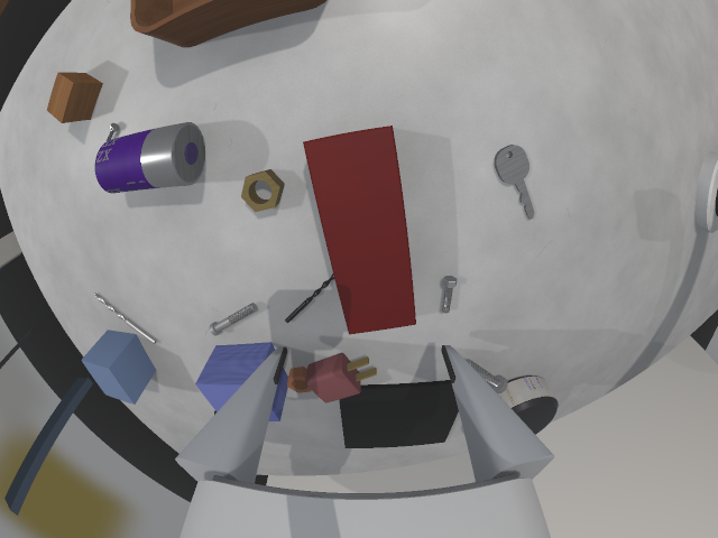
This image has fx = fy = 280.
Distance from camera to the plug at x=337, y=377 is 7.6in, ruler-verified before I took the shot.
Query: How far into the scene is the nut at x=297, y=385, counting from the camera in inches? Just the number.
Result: 8.7
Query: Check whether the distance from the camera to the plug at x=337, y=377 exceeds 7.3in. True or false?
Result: True
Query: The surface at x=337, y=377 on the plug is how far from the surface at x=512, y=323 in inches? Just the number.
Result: 5.7
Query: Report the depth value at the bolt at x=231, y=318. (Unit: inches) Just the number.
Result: 7.4
